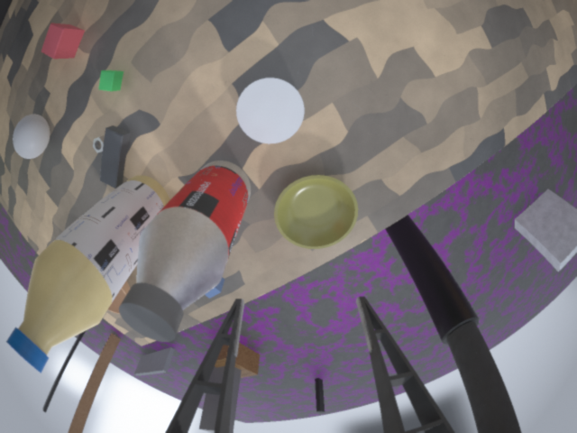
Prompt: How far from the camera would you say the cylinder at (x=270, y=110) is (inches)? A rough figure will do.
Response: 7 inches

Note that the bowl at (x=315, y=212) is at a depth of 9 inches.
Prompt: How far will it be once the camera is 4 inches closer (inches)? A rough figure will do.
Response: 5 inches

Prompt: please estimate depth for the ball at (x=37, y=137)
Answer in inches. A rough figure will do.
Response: 6 inches

